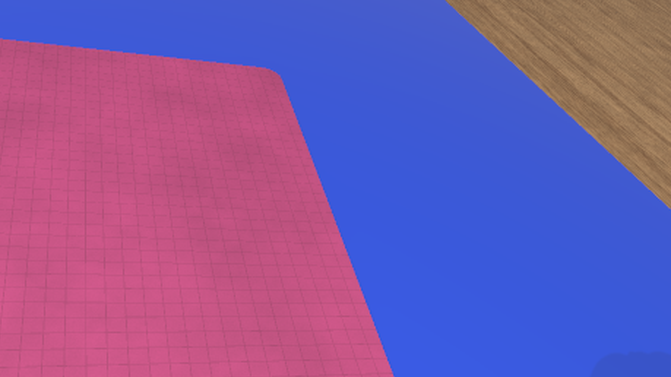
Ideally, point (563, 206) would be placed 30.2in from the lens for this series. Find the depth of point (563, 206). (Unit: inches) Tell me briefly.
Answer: Maybe 21.3in.
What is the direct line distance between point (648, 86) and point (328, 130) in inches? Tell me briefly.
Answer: Estimated: 91.5in.
